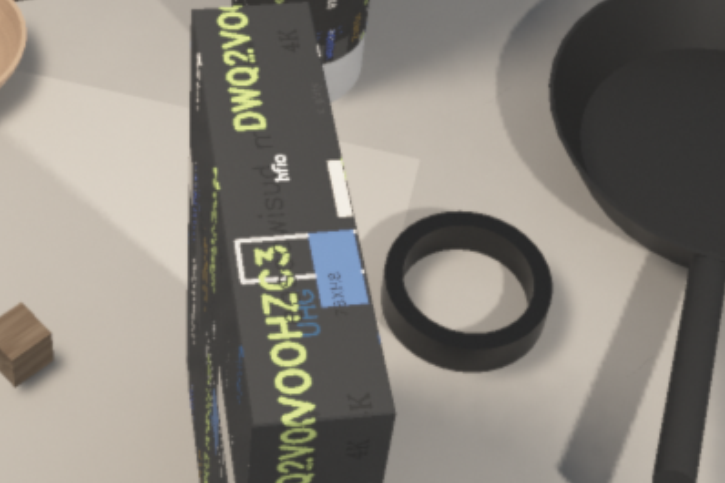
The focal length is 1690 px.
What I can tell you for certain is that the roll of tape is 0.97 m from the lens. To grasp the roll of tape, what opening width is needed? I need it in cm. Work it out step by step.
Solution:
Distance from the camera ≈ 97.0 cm, as given
Edges: (382, 275), (547, 308)
Apparent size = √((547 - 382)² + (308 - 275)²) = 168 px
Actual size = distance from the camera · apparent size / focal length = 97.0 · 168 / 1690 = 9.6 cm
